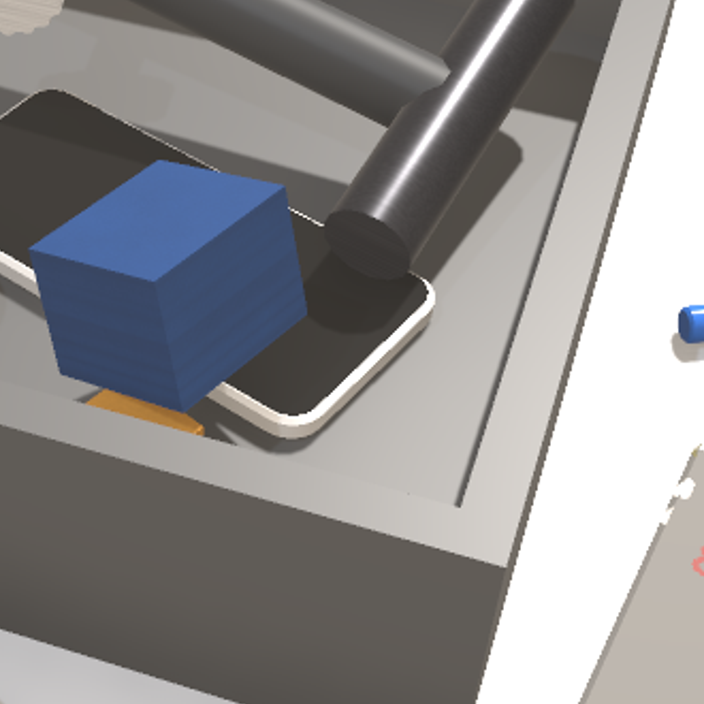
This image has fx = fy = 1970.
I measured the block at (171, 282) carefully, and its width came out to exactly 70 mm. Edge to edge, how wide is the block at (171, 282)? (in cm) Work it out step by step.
Physical size = 7.0 cm (as stated)
Answer: 7.0 cm
